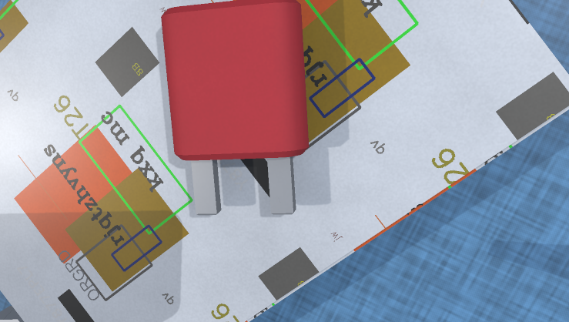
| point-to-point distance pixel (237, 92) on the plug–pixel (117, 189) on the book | 2.2 in. |
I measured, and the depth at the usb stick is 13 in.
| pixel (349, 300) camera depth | 7.4 in. |
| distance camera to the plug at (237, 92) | 5.2 in. |
